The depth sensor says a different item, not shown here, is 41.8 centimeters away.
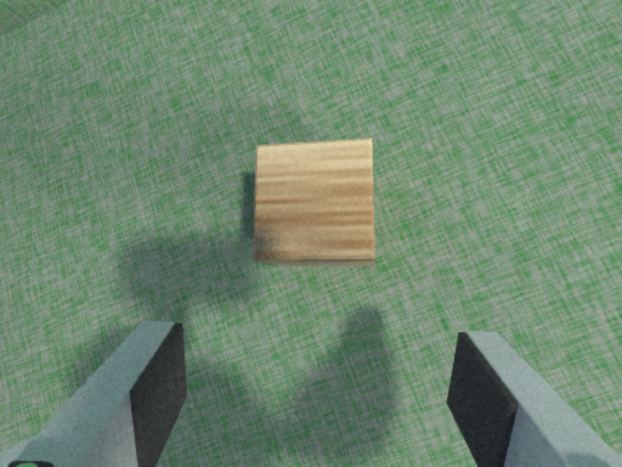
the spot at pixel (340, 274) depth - 17.9 centimeters
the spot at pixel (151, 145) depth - 20.7 centimeters
